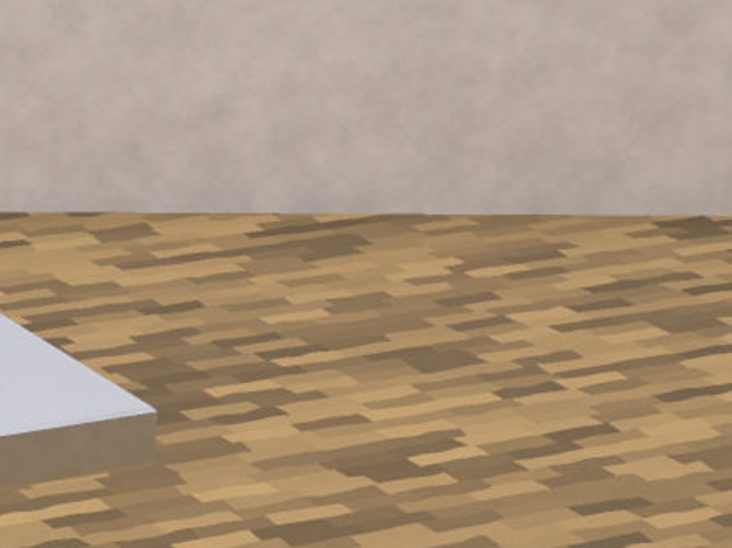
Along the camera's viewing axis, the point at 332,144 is 4.48 meters out.
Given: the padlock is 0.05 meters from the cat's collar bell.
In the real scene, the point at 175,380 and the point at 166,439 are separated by 0.19 meters, point to point.
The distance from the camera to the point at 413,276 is 4.28 meters.
